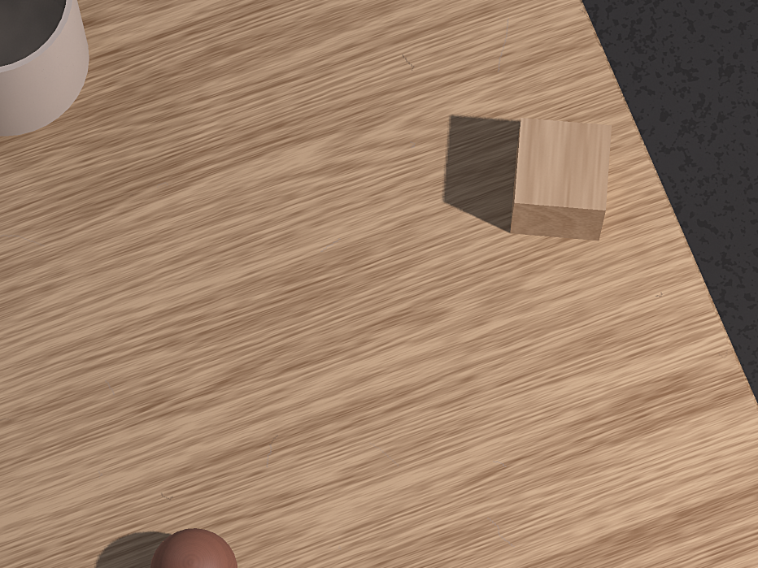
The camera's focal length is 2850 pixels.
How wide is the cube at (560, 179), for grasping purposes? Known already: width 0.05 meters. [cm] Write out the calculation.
Actual size ≈ 5.0 cm (from the question)
No estimate is needed, so the answer is 5.0 cm.
